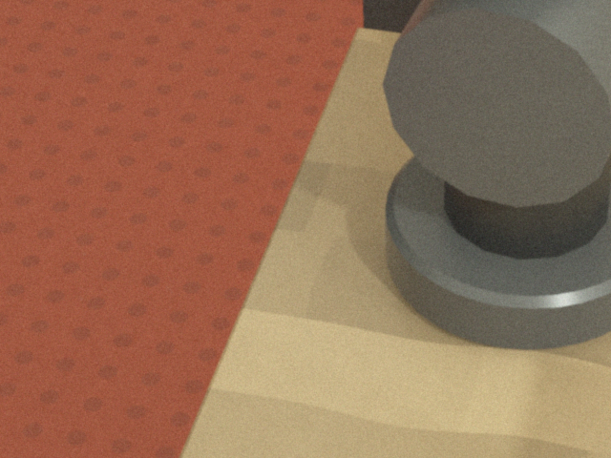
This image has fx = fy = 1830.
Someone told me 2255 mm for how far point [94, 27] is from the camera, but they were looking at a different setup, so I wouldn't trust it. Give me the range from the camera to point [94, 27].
It's 2528 mm away.
